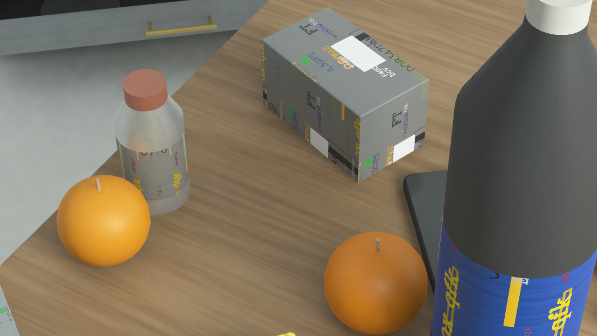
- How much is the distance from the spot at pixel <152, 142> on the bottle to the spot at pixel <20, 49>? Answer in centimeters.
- 156.8 cm.
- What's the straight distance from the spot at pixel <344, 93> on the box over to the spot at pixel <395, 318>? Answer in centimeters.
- 18.9 cm.
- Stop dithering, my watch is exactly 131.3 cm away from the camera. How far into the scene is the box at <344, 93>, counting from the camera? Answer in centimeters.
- 90.8 cm.
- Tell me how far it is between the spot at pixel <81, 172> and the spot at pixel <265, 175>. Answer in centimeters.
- 138.1 cm.
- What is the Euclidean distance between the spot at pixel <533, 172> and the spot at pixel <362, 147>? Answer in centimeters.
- 31.2 cm.
